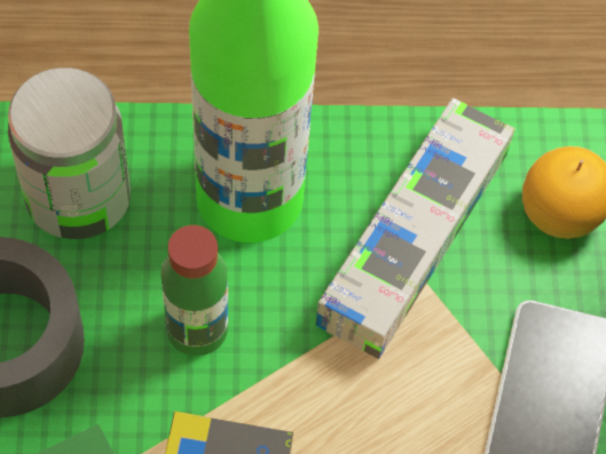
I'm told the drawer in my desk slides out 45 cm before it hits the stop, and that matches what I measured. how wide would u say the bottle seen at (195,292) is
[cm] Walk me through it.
Depth ~ 87.7 cm
Opposite edges: (163, 290), (227, 290)
Span in the image = 227 - 163 = 64 px
Focal length ~ 1400 px
True span = depth * span in the image / focal length = 87.7 * 64 / 1400 = 4.0 cm
